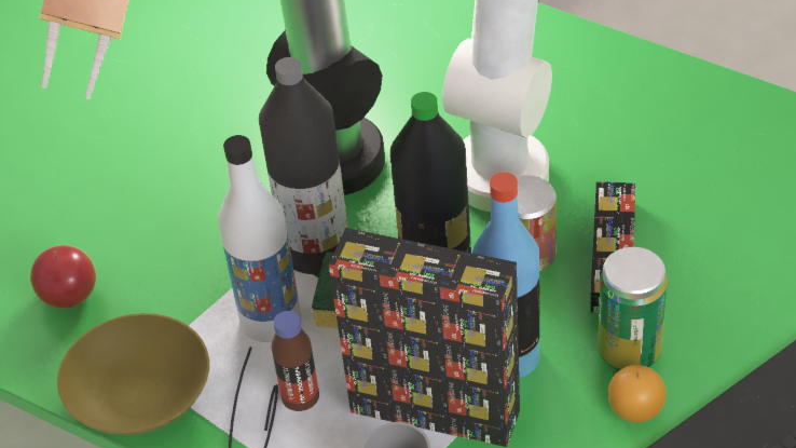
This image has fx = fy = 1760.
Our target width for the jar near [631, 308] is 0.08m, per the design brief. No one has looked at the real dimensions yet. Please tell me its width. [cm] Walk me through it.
Distance ≈ 204.4 cm
Endpoints: (599, 307), (664, 310)
Span in pixels = √((664 - 599)² + (310 - 307)²) = 65 px
Real span = distance × span in pixels / focal length = 204.4 × 65 / 1760 = 7.5 cm
